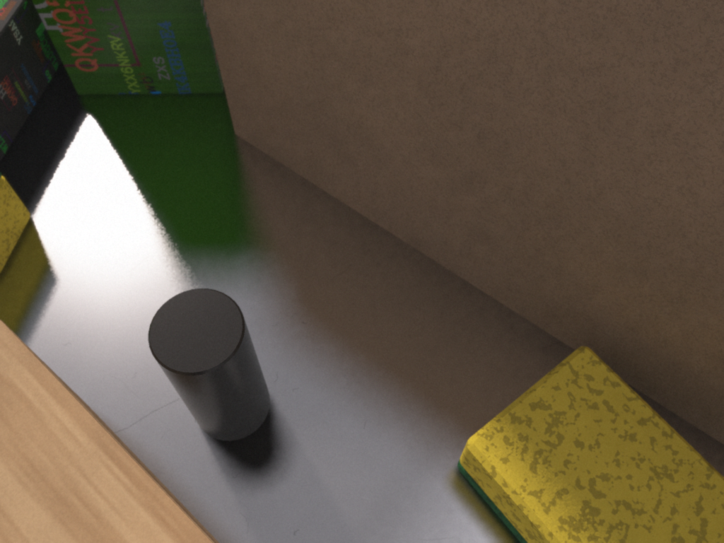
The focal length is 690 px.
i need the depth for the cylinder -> 20.1 centimeters
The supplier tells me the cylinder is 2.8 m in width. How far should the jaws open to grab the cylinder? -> It looks closer to 2.8 centimeters, so I'd double-check that 2.8 m.
